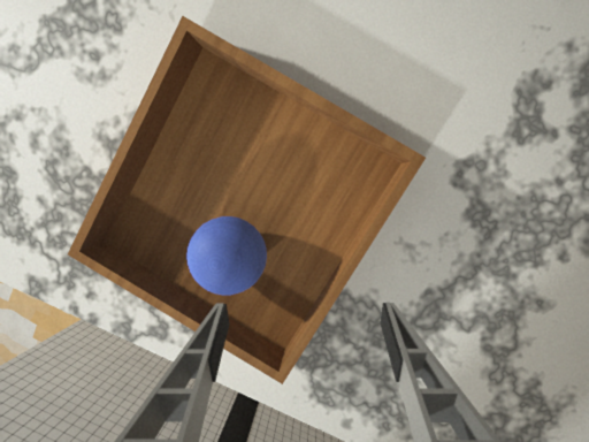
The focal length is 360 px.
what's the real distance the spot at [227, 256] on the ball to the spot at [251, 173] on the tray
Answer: 7.7 cm
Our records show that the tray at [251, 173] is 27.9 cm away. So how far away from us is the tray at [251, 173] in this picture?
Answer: 27.9 cm
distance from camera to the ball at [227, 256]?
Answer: 23.1 cm
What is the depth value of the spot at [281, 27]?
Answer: 26.7 cm
